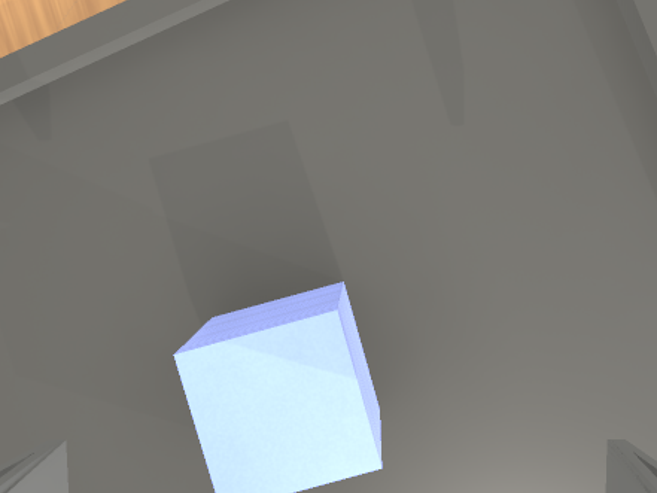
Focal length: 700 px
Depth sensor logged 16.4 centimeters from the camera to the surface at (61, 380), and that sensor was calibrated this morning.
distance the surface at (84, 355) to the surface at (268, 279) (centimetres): 4.5
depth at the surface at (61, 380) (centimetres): 16.4
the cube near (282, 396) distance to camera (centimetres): 13
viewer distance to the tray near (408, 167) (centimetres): 15.4
